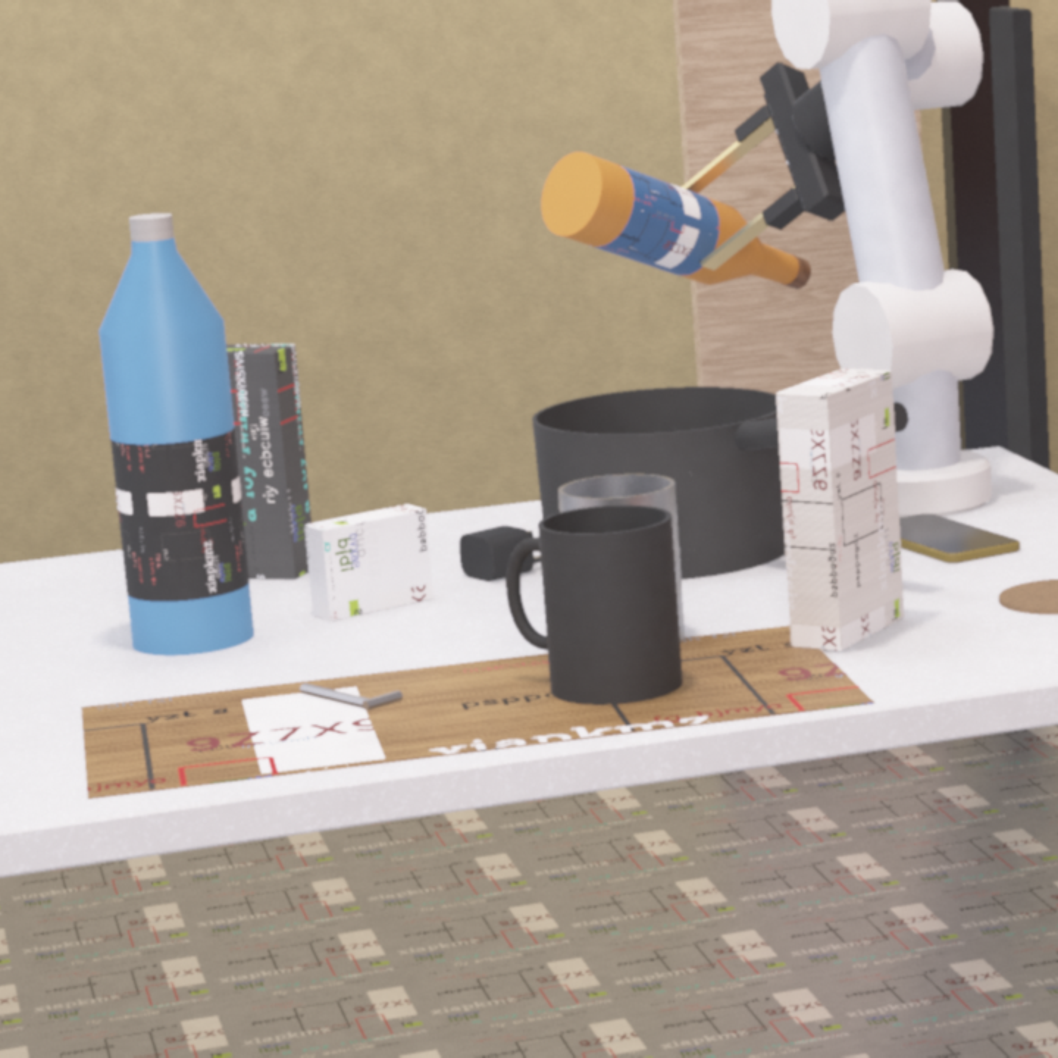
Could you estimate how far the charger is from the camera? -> 8 ft or so.
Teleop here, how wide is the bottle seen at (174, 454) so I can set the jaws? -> My estimate is 0.3 ft.
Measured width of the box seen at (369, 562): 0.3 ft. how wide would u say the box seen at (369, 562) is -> 0.3 ft, as you mentioned.
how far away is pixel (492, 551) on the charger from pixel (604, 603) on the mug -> I get 1.2 ft.
